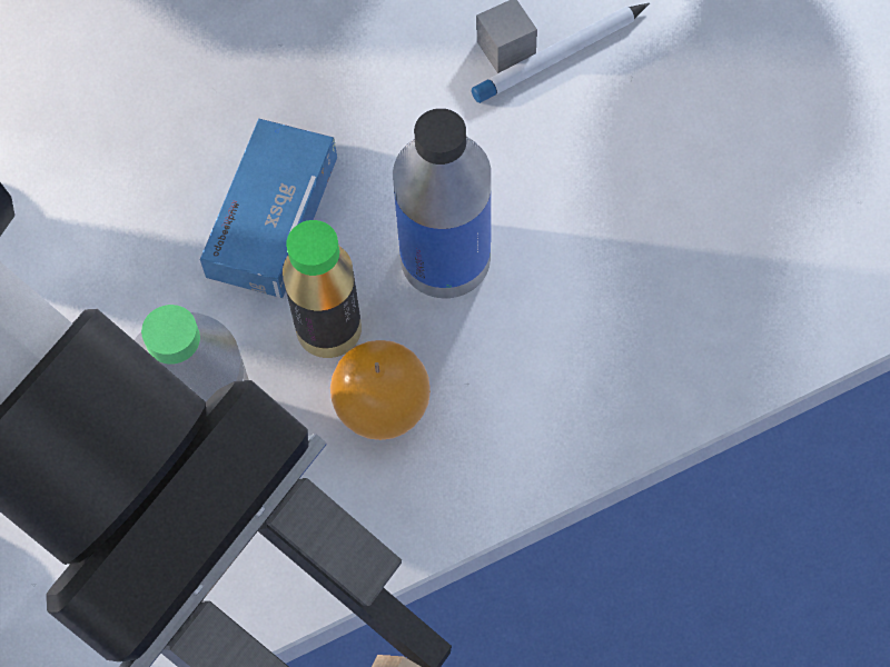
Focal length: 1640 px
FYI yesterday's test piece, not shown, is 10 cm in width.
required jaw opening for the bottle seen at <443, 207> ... 5.7 cm.
